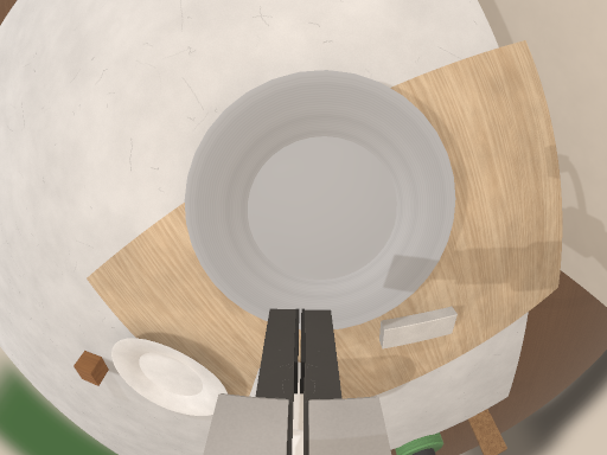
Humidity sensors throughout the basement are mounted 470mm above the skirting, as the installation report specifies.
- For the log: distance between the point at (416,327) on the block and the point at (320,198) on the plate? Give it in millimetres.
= 137
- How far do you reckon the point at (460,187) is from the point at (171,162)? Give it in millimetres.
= 204
